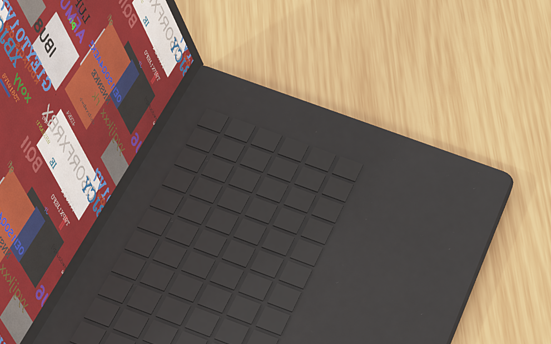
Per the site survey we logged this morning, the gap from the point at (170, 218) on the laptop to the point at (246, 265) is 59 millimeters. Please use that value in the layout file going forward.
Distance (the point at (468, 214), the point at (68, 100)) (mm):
269
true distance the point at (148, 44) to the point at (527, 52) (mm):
287
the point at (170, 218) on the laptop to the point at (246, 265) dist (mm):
59
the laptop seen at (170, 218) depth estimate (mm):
1042
